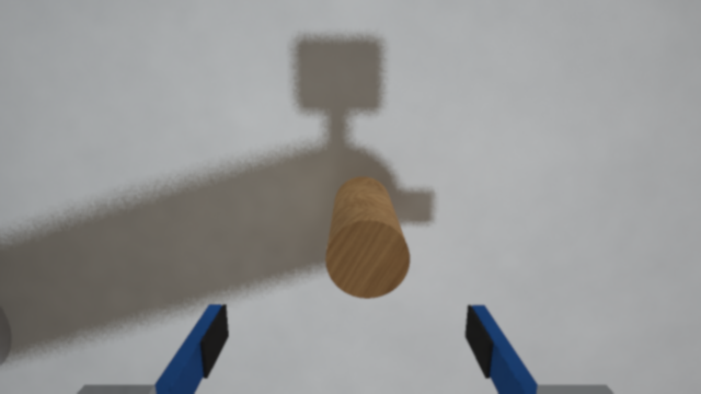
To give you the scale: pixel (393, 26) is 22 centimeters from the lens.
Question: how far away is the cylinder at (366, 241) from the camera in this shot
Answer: 15.9 centimeters.

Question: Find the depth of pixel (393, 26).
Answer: 22 centimeters.

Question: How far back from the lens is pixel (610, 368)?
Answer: 27.8 centimeters.

